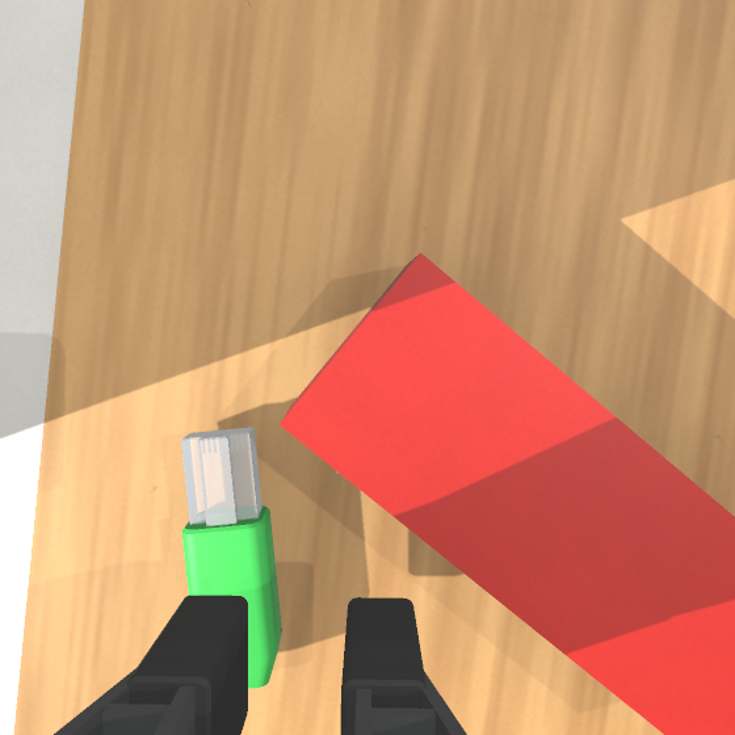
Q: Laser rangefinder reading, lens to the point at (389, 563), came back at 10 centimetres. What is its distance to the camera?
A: 10 centimetres
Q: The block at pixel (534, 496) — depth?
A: ~8.2 centimetres
